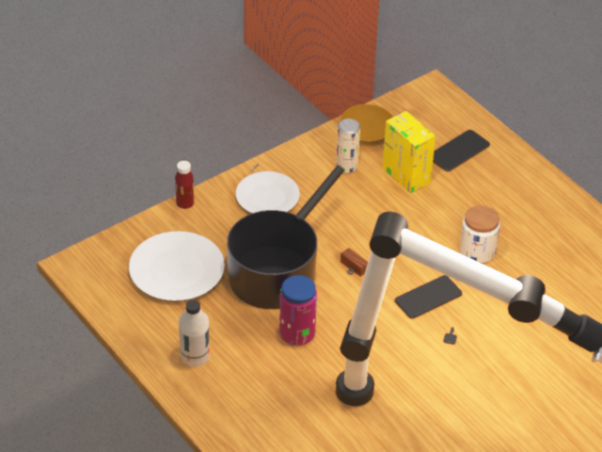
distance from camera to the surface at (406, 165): 4.01 metres
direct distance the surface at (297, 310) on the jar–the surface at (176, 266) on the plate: 0.38 metres
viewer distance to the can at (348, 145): 4.03 metres
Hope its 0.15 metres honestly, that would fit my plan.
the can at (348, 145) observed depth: 4.03 metres
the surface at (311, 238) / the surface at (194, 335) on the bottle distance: 0.39 metres
